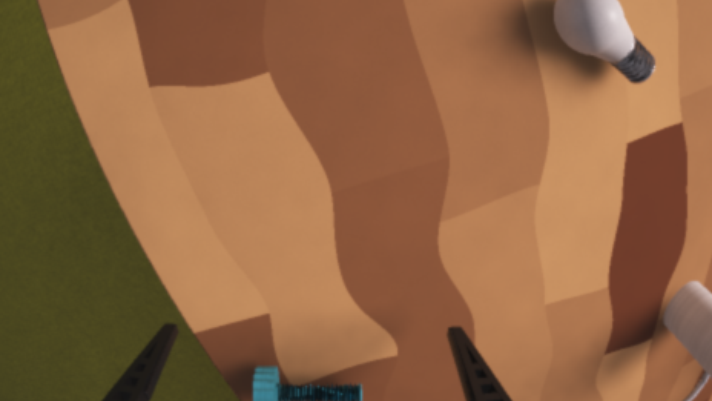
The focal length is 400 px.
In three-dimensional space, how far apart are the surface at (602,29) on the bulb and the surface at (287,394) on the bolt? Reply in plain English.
A string stretched from the surface at (602,29) on the bulb to the surface at (287,394) on the bolt would measure 174 mm.

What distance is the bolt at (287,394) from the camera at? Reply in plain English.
The bolt at (287,394) has a depth from the camera of 150 mm.

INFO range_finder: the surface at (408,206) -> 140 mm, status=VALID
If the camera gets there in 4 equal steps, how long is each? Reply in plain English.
That would be 35 mm.

